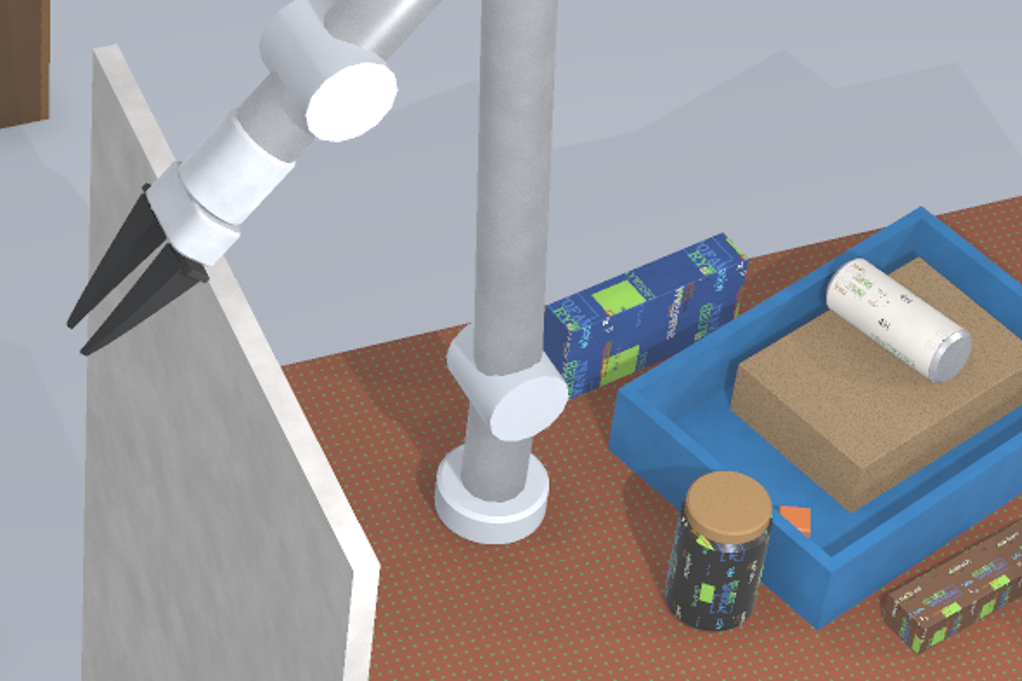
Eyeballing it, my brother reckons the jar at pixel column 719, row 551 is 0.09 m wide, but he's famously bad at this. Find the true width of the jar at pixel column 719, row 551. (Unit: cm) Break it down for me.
Depth ≈ 318.2 cm
Edge pixels: (674, 541), (762, 560)
Span in the image = √((762 − 674)² + (560 − 541)²) = 90 px
Focal length ≈ 3880 px
Actual span = depth × span in the image ÷ focal length = 318.2 × 90 ÷ 3880 = 7.4 cm
